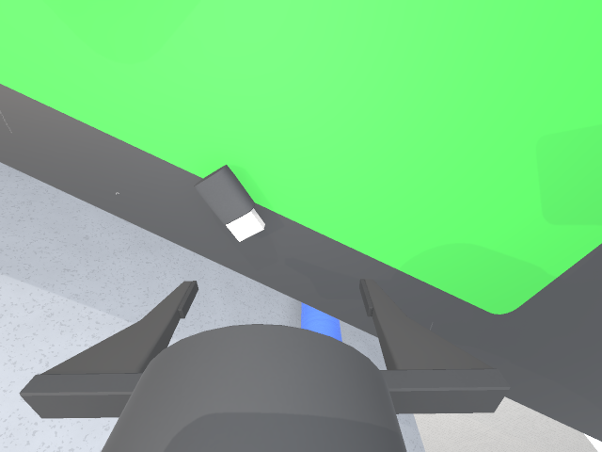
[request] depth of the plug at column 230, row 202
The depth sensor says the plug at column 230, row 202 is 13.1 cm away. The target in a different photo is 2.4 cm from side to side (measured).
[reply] 13.1 cm.
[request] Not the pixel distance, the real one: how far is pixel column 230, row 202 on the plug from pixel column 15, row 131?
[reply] 11 cm.
